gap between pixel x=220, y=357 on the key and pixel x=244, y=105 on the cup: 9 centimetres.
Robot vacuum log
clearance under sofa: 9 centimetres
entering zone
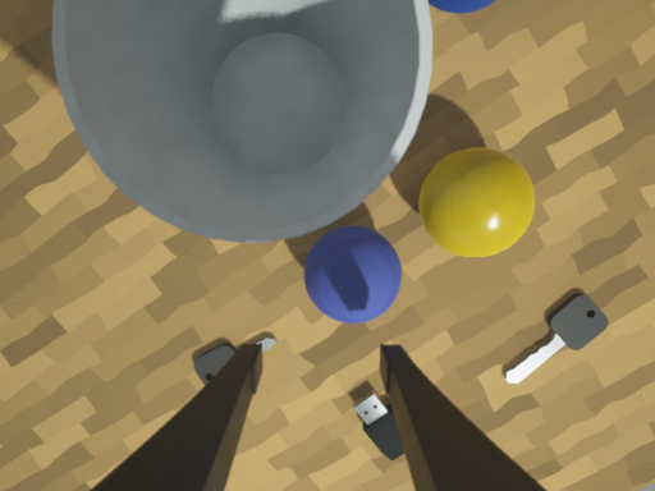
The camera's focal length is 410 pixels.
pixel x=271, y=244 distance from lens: 15 centimetres.
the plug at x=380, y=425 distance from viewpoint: 15 centimetres.
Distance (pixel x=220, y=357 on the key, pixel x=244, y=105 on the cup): 9 centimetres.
